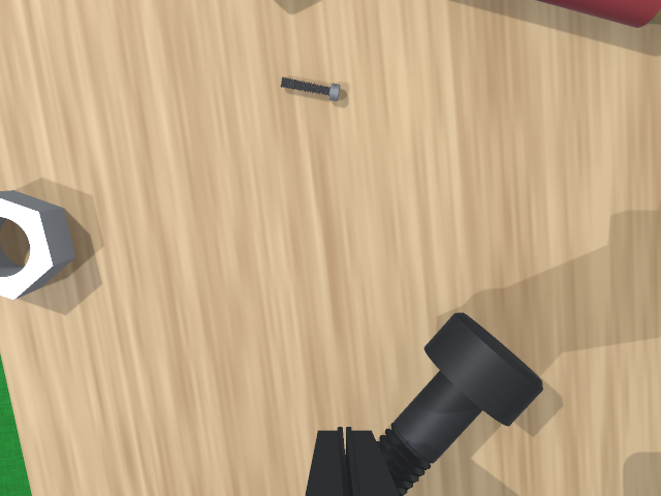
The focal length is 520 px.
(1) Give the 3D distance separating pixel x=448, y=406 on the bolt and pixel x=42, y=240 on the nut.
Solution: about 11.8 cm
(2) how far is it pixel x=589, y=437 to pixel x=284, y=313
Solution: about 10.4 cm
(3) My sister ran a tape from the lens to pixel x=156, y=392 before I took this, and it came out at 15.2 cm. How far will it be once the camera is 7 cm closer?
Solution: 8.2 cm
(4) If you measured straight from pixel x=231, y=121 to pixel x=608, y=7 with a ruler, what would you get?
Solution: about 9.7 cm
